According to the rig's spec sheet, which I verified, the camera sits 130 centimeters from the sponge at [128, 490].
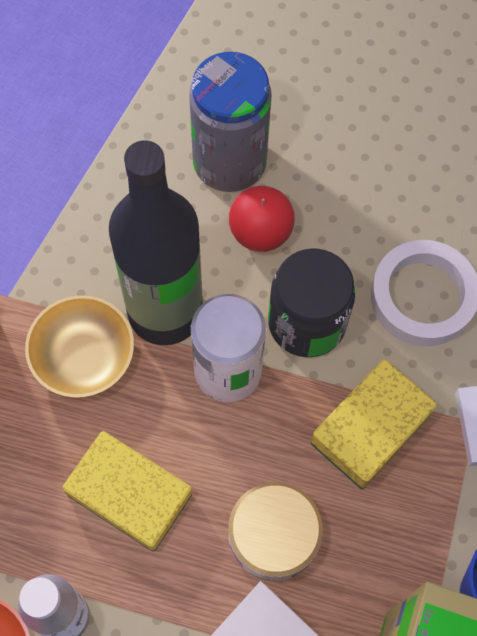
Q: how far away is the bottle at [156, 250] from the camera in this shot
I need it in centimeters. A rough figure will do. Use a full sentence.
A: The distance between the lens and the bottle at [156, 250] is 116 centimeters.
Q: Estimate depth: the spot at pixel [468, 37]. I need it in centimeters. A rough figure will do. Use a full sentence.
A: The distance from the camera to the spot at pixel [468, 37] is 160 centimeters.
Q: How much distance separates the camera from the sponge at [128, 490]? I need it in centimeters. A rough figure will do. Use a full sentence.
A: The sponge at [128, 490] is at a depth of 130 centimeters.
